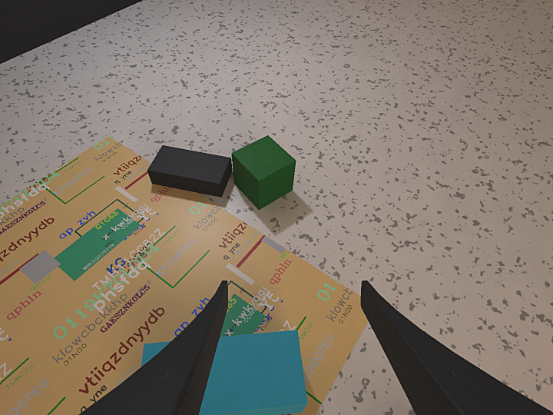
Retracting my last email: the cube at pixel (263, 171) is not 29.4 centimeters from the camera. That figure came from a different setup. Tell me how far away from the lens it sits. Somewhere near 37.8 centimeters.
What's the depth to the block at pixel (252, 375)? Approximately 26.1 centimeters.
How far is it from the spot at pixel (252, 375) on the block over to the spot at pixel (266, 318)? approx 7.5 centimeters
